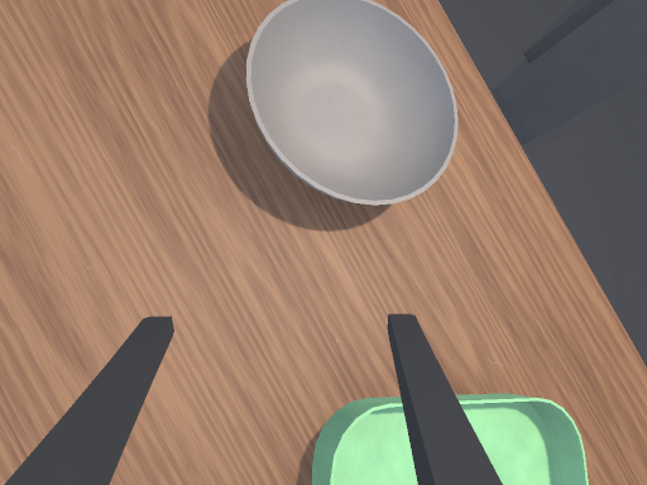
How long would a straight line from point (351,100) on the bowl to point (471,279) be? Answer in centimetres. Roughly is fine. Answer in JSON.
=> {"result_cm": 17}
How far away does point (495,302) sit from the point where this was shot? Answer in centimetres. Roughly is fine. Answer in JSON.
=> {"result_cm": 35}
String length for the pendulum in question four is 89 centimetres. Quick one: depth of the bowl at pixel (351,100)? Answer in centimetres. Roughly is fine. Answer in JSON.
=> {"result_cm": 33}
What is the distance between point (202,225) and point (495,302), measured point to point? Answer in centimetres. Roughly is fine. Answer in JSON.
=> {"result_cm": 23}
